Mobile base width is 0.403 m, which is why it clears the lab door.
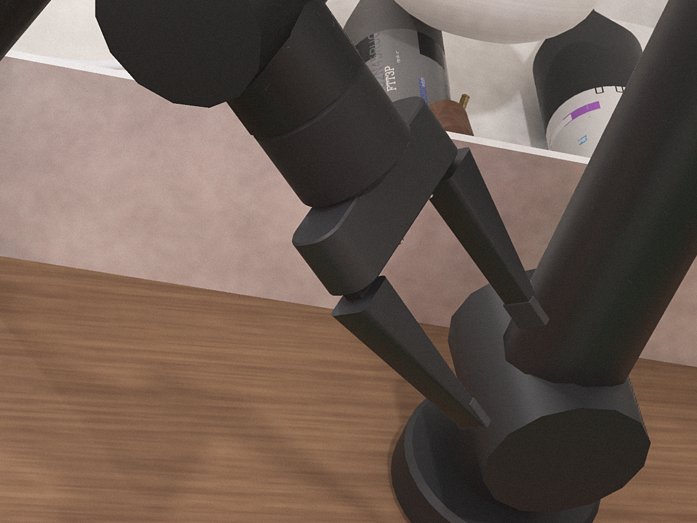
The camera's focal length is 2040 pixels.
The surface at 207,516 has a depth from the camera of 1.25 m.
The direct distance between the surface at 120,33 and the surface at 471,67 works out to 0.73 m.
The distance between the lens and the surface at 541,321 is 1.088 m.
